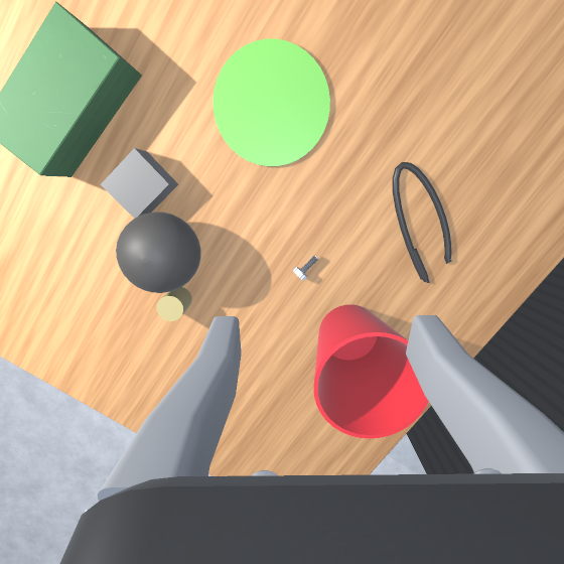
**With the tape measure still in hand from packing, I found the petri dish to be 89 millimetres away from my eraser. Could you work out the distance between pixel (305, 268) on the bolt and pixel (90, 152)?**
212 millimetres

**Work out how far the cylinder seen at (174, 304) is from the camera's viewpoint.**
321 millimetres

